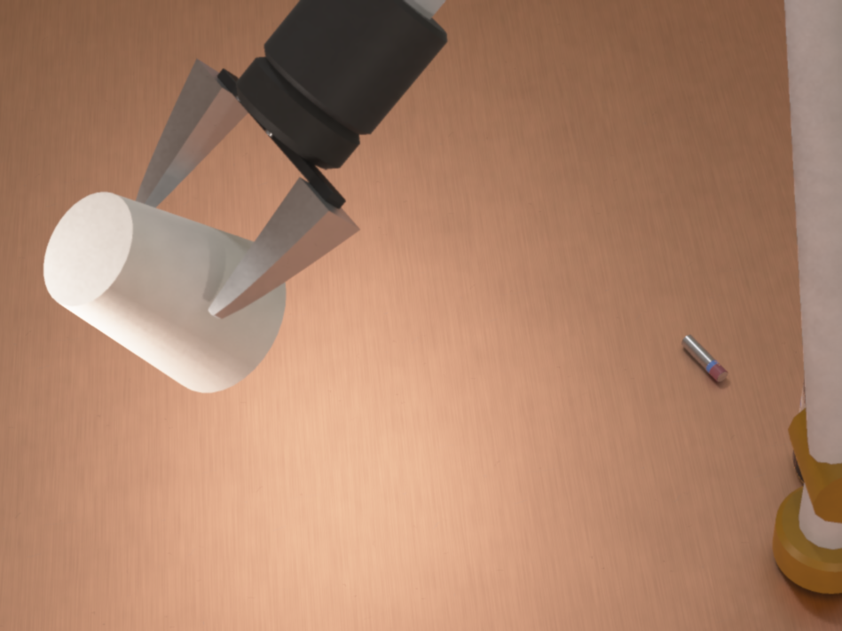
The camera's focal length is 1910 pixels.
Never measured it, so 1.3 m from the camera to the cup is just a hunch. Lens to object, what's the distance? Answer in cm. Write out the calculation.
Real size ≈ 12.7 cm
Edges: (65, 213), (270, 347)
Size in pixels = √((270 - 65)² + (347 - 213)²) = 245 px
Distance from the camera = focal length · real size / size in pixels = 1910 · 12.7 / 245 = 99.0 cm
